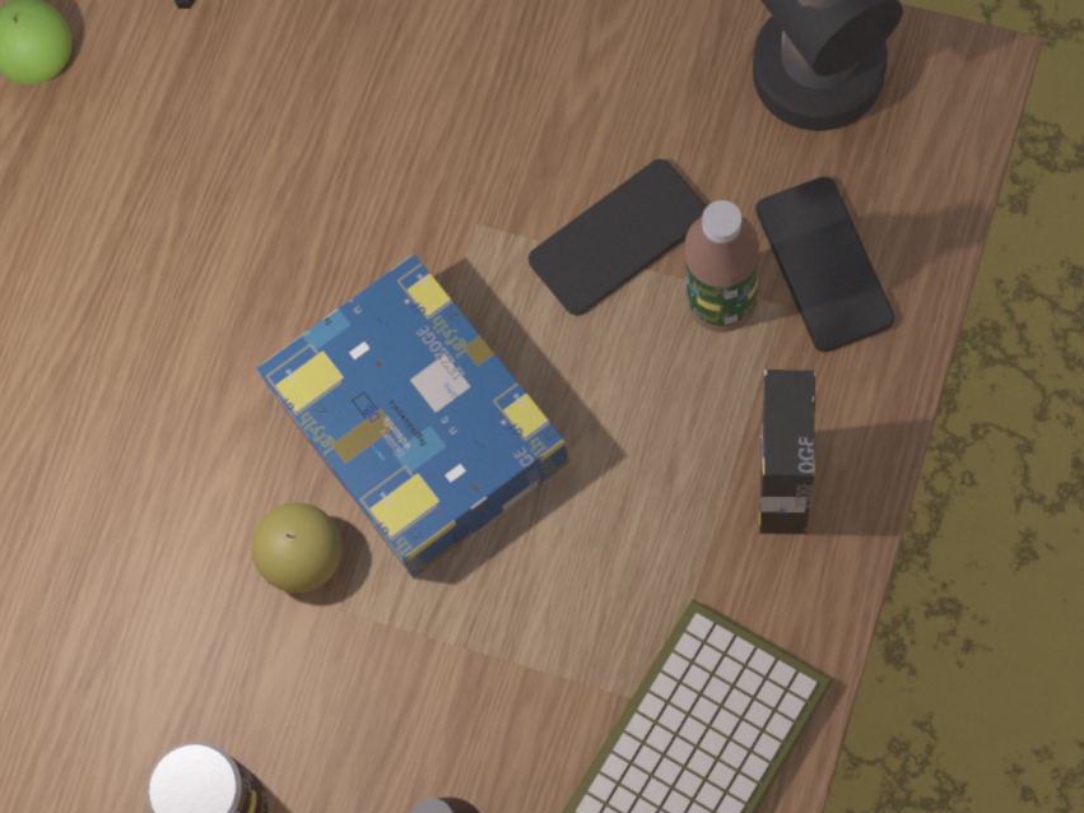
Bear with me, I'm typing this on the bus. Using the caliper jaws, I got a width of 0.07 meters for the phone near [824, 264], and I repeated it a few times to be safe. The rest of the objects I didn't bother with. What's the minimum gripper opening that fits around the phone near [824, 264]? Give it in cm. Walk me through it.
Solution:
Physical span = 7.0 cm (from the question)
So the width is 7.0 cm.
